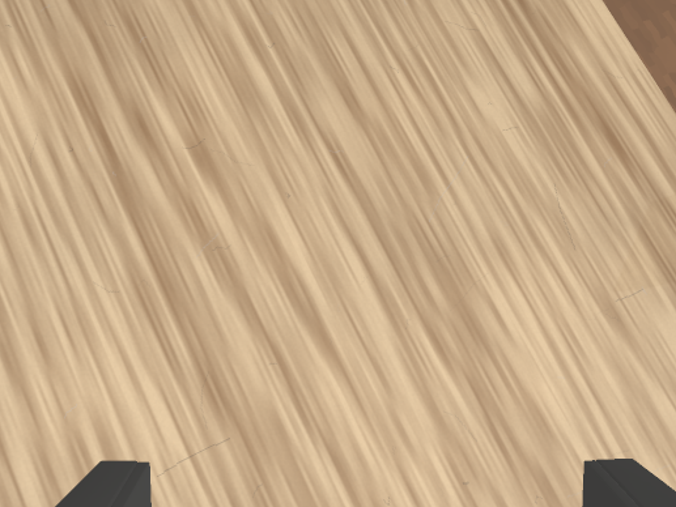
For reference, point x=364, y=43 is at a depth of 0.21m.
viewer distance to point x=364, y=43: 0.21m
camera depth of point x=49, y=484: 0.162m
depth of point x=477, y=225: 0.2m
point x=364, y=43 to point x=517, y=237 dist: 0.074m
